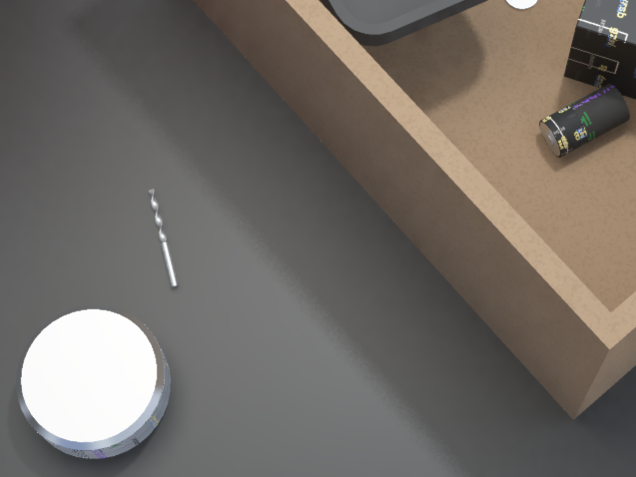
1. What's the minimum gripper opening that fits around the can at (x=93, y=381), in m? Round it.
0.09 m
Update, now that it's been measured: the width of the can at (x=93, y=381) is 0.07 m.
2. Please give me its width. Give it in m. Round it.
0.07 m
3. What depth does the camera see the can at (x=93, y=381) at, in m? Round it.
0.73 m
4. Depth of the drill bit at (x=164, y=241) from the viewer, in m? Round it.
0.77 m
